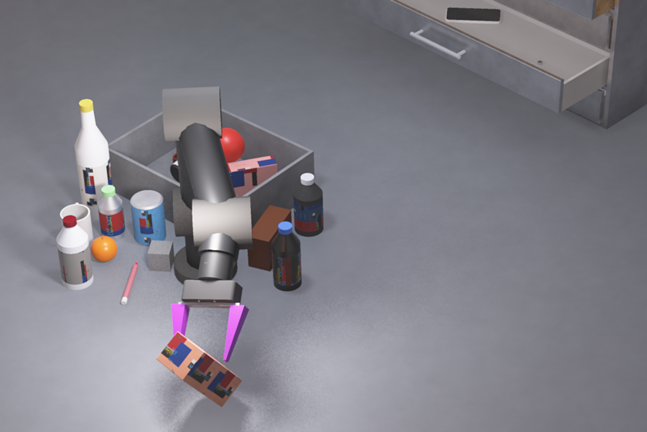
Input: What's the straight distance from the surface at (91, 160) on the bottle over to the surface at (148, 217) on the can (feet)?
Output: 0.6 feet.
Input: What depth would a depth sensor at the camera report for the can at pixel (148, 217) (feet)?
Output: 12.2 feet.
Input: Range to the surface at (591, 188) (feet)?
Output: 12.8 feet.
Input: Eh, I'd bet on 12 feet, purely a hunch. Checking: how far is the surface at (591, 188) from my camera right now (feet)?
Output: 12.8 feet.
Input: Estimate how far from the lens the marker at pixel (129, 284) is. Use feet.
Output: 11.9 feet.
